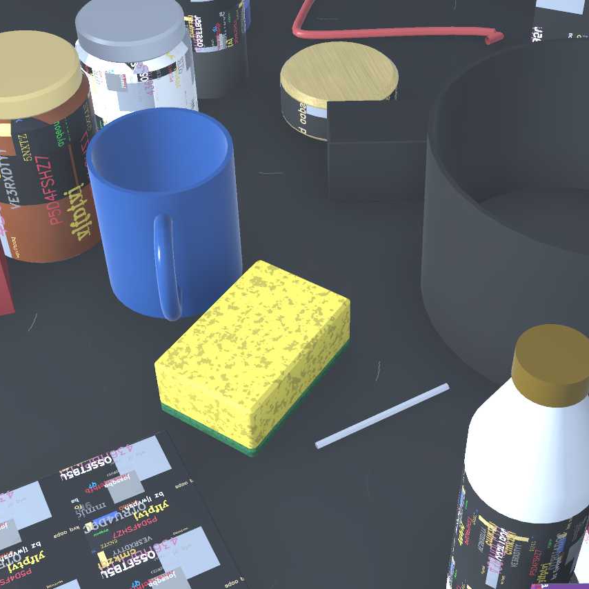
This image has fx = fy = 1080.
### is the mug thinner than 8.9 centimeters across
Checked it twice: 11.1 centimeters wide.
No.

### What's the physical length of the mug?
17.3 centimeters.

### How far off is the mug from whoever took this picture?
82.2 centimeters.

